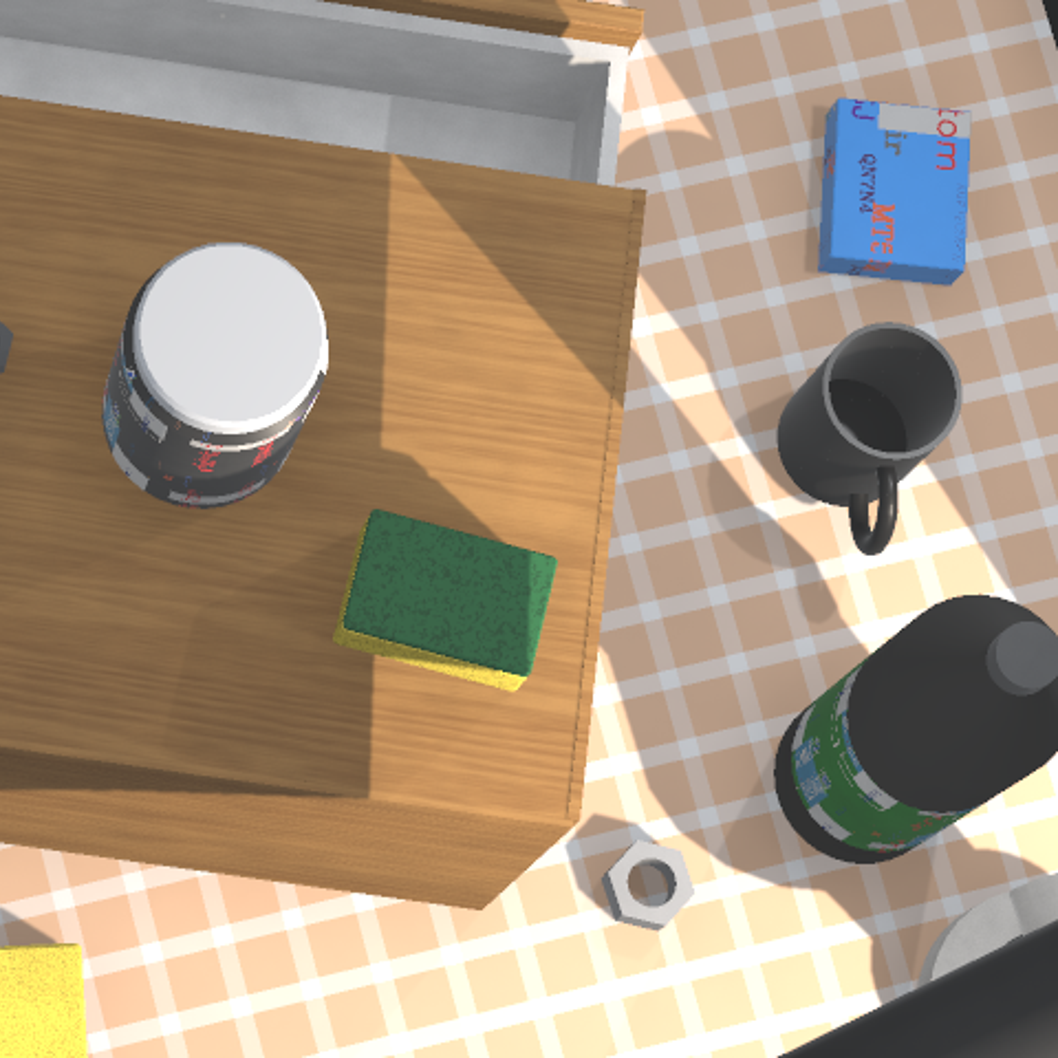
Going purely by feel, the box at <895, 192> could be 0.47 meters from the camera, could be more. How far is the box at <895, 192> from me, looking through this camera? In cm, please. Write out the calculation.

Actual span: about 7.5 cm
Opposite edges: (822, 188), (967, 195)
Span in pixels = sqrt((967 - 822)^2 + (195 - 188)^2) = 145 px
Focal length: about 4590 px
Depth = focal length * actual span / span in pixels = 4590 * 7.5 / 145 = 237.4 cm
